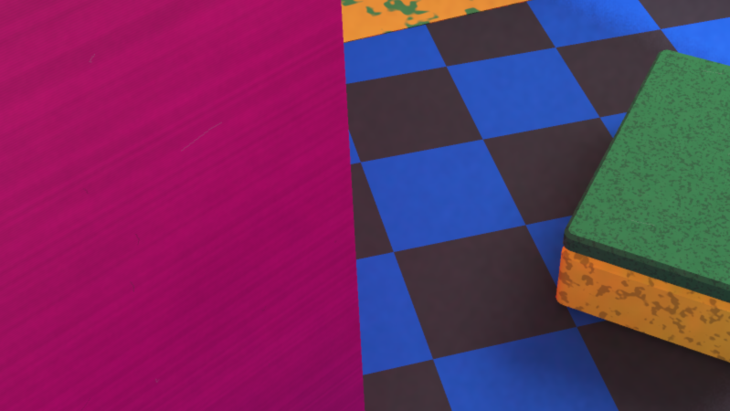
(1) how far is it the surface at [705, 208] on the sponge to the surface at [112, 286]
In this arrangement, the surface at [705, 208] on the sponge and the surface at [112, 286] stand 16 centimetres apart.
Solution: 16 centimetres.
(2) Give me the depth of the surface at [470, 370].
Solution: 27.2 centimetres.
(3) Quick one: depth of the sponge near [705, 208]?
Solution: 27.1 centimetres.
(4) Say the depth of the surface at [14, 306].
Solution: 15.6 centimetres.
